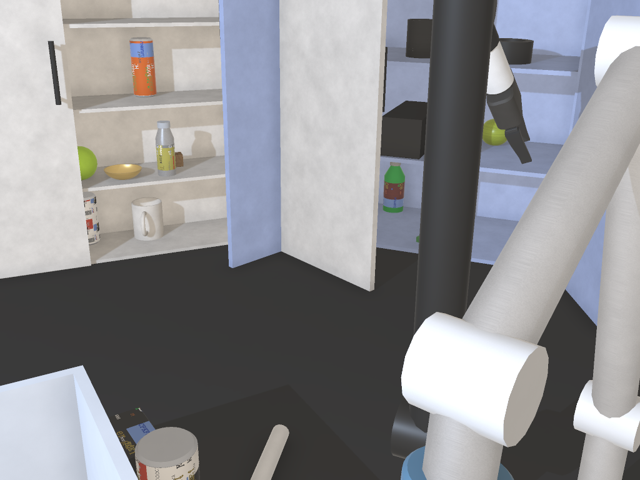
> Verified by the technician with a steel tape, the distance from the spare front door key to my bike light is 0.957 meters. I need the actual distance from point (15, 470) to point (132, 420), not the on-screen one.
0.18 meters.
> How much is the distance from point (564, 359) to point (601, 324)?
0.551 meters.
